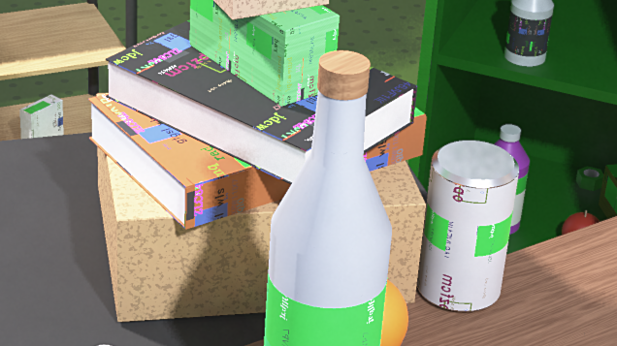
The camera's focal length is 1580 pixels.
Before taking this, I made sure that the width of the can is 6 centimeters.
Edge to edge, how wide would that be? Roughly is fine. 6 centimeters.
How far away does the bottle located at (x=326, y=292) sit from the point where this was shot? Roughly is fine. 91 centimeters.
